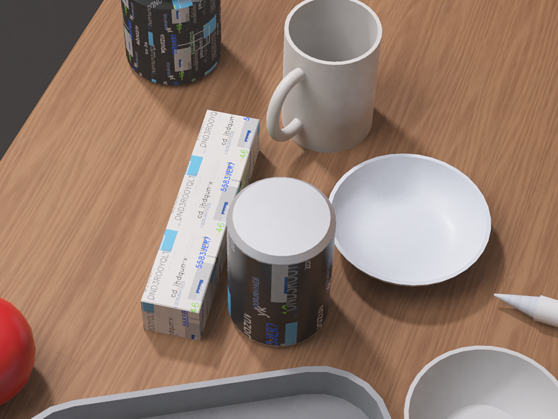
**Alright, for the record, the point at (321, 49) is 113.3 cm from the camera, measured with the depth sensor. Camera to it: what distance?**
113.3 cm.

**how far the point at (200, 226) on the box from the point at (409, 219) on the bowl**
Approx. 16.6 cm.

